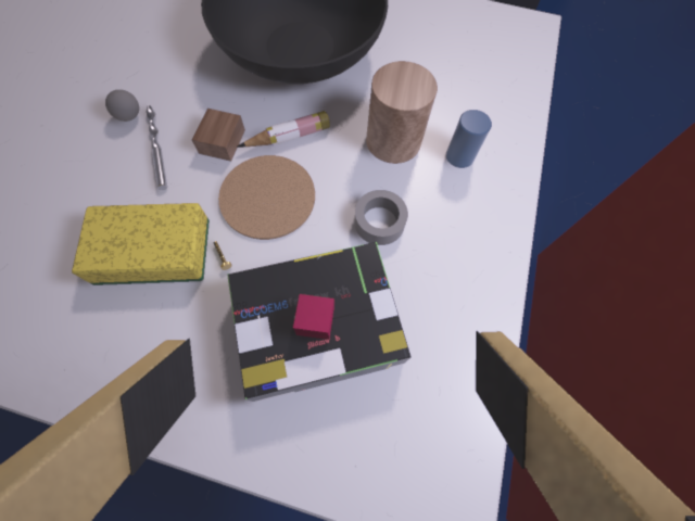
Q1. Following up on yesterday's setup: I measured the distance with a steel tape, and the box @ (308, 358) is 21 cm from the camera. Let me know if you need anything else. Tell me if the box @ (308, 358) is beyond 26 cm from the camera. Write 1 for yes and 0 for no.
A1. 0

